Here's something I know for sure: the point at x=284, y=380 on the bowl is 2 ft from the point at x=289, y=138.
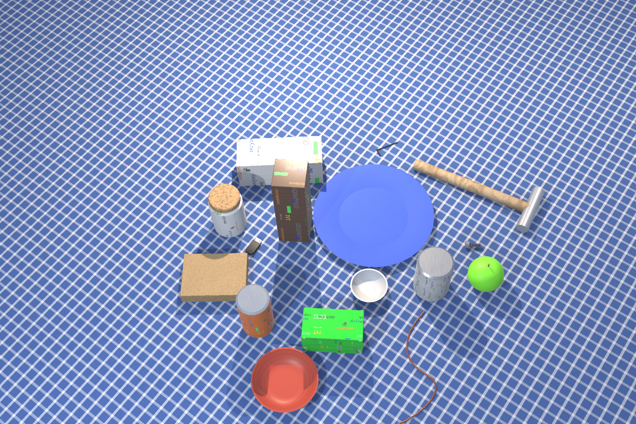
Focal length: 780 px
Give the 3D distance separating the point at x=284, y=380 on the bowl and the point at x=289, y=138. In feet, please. 2
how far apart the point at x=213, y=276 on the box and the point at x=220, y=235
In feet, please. 0.4
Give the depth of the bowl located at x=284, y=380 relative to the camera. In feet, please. 5.6
